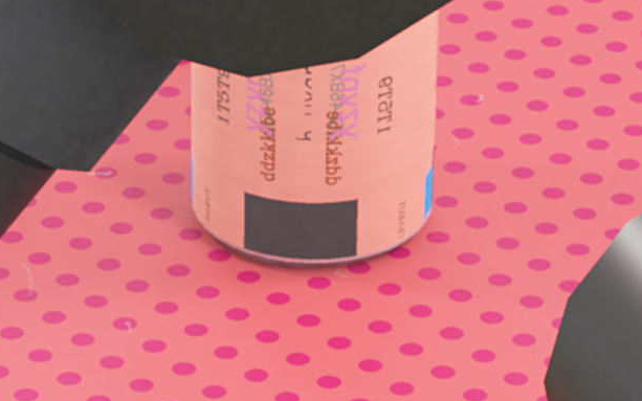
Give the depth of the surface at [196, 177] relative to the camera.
~4.3 ft

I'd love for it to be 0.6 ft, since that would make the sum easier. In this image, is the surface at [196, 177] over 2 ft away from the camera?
Yes

